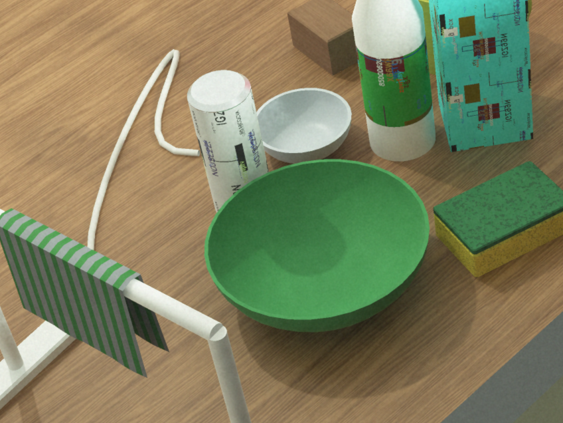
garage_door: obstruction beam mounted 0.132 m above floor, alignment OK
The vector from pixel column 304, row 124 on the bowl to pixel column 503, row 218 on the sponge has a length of 0.247 m.
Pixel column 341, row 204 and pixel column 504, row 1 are 0.216 m apart.
